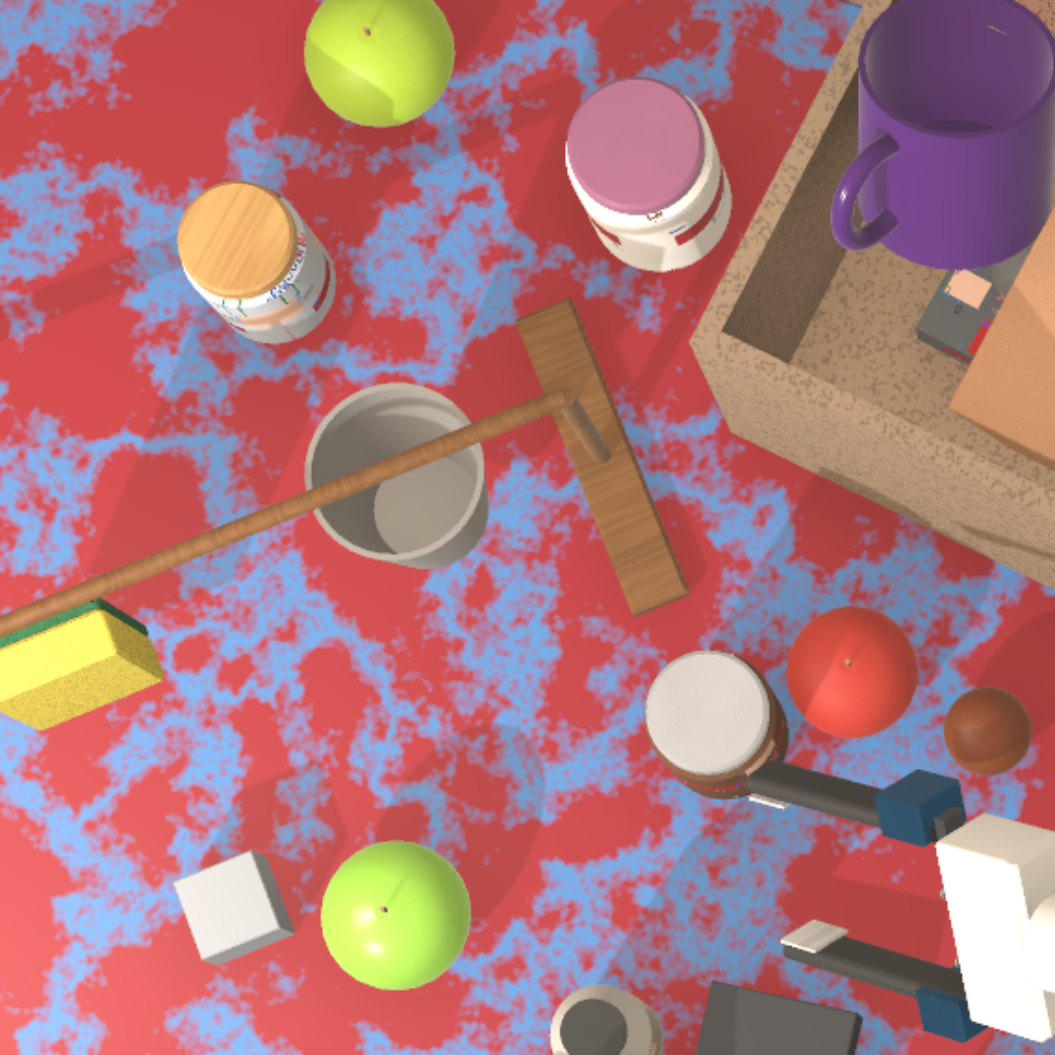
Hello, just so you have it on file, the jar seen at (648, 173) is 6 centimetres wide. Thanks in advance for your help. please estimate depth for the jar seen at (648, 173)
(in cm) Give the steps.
Real size = 6.0 cm (from the question)
Endpoints: (585, 205), (713, 141)
Apparent size = √((713 − 585)² + (205 − 141)²) = 143 px
Focal length ≈ 4480 px
Depth = focal length × real size ÷ apparent size = 4480 × 6.0 ÷ 143 = 188.0 cm
